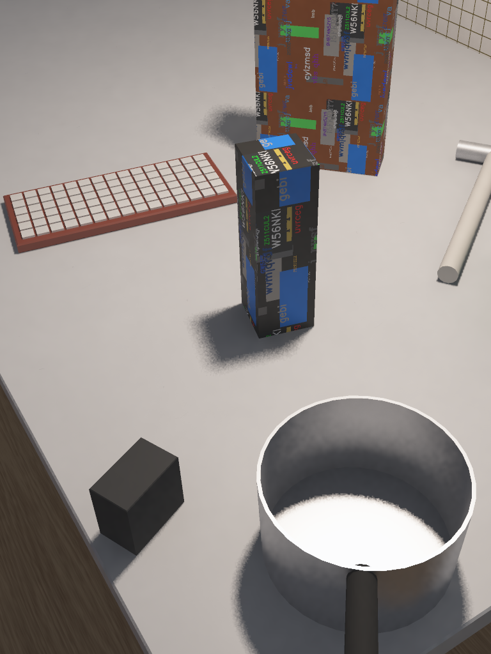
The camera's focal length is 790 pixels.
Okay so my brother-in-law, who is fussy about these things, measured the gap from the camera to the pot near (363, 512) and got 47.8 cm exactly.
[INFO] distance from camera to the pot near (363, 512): 47.8 cm
